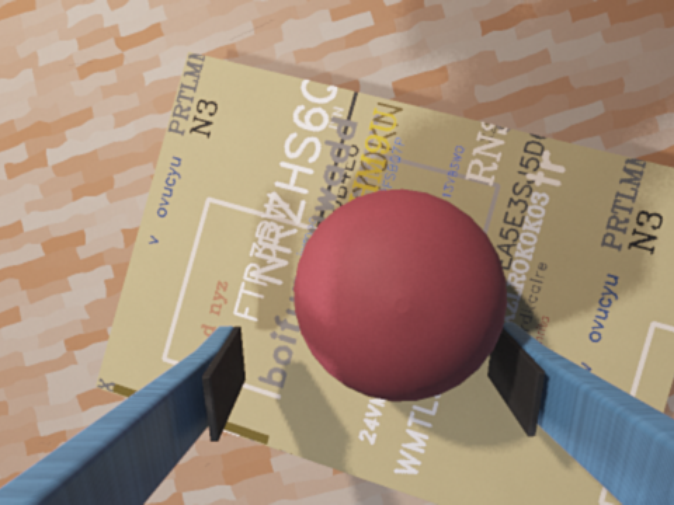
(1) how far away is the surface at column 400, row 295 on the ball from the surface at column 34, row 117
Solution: Approx. 0.241 meters
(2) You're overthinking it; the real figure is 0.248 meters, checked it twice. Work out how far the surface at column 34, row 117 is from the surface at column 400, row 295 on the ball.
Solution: 0.248 meters
